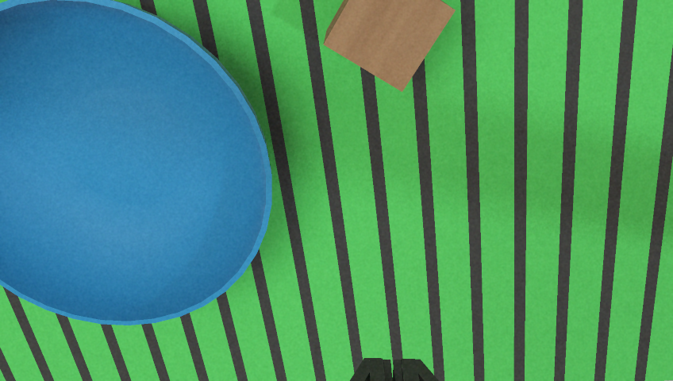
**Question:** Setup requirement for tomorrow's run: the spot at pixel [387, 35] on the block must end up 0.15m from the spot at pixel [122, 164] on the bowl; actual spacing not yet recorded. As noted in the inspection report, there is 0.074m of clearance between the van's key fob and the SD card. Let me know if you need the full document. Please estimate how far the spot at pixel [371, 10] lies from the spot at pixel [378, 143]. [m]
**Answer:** 0.09m

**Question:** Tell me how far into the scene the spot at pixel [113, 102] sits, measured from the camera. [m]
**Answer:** 0.315m

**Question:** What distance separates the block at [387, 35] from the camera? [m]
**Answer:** 0.259m

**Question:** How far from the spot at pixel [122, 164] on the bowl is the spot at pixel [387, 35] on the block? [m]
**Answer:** 0.174m

